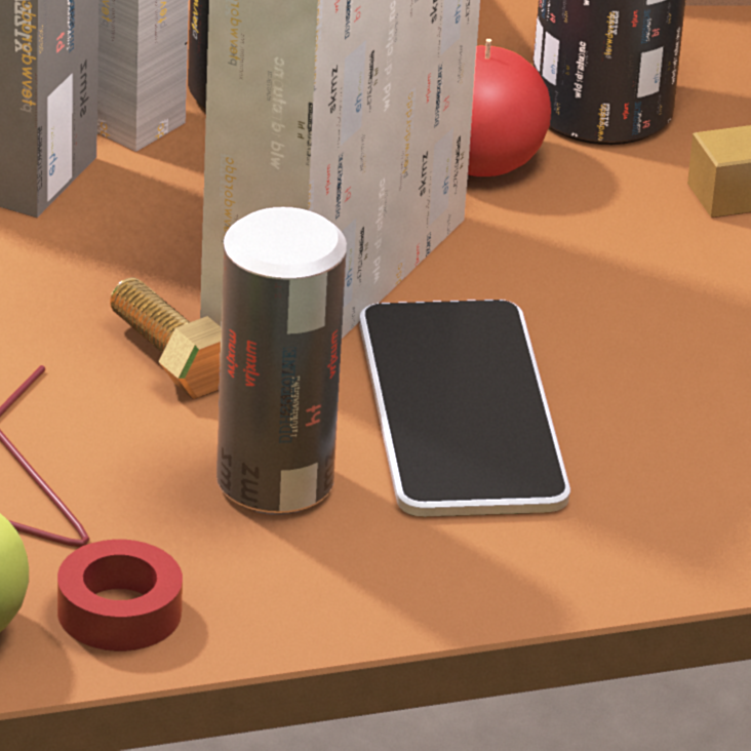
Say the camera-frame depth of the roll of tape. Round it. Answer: 6 feet
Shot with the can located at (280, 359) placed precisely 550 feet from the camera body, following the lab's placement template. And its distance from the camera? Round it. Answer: Roughly 6 feet. The 550 feet figure must have the wrong number or unit.
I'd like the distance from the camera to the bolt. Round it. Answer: 6 feet
